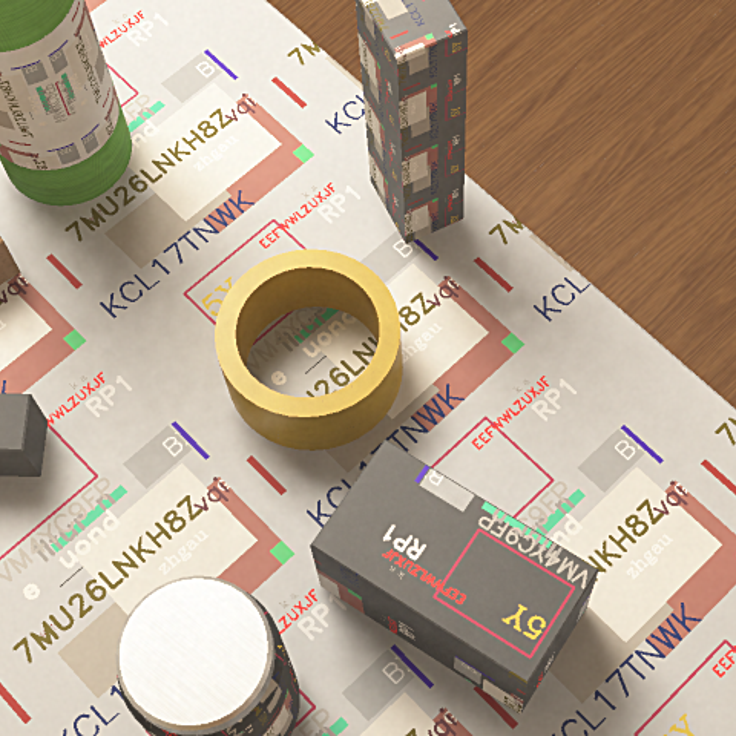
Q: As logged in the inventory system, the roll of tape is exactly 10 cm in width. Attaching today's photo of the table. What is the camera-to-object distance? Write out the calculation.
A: Physical size ≈ 10.0 cm (from the question)
Endpoints: (223, 371), (400, 327)
Apparent size = √((400 - 223)² + (371 - 327)²) = 182 px
Focal length ≈ 1530 px
Distance = focal length · physical size / apparent size = 1530 · 10.0 / 182 = 84.1 cm
